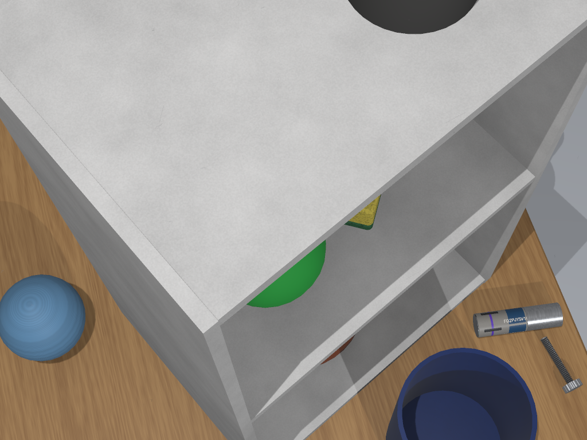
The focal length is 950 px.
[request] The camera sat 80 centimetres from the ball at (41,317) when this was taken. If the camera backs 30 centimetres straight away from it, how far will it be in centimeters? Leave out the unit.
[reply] 110
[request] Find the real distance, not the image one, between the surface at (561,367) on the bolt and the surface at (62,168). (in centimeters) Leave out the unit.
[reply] 55
